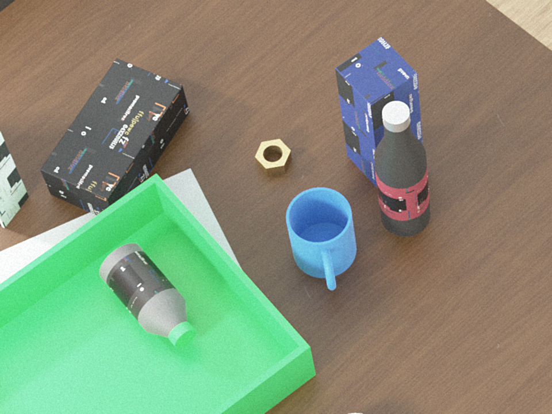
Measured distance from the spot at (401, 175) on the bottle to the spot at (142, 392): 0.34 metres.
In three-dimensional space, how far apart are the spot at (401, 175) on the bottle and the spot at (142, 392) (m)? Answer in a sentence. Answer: In the real scene, the spot at (401, 175) on the bottle and the spot at (142, 392) are separated by 0.34 metres, point to point.
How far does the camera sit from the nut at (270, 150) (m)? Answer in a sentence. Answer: The camera sees the nut at (270, 150) at a depth of 2.01 metres.
